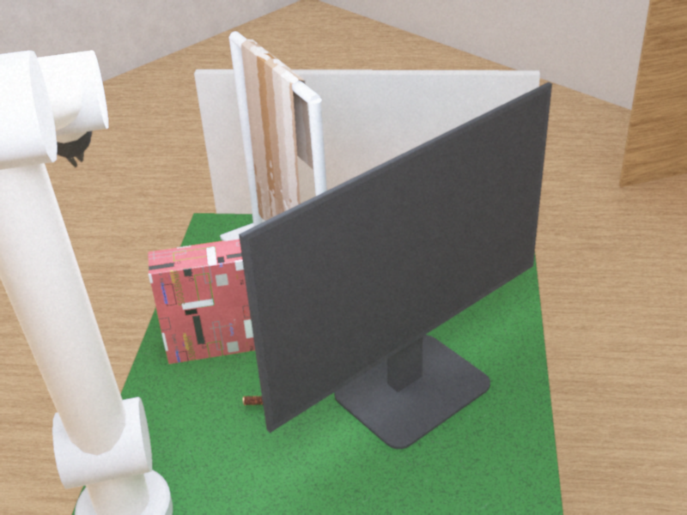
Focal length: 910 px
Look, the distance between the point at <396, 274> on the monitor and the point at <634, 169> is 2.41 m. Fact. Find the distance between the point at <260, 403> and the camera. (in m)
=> Depth: 1.58 m.
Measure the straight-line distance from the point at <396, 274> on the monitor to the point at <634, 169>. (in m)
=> No need to estimate: it's 2.41 m.
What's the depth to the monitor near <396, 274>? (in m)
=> The depth is 1.41 m.
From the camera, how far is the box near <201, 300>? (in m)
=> The camera is 1.61 m from the box near <201, 300>.
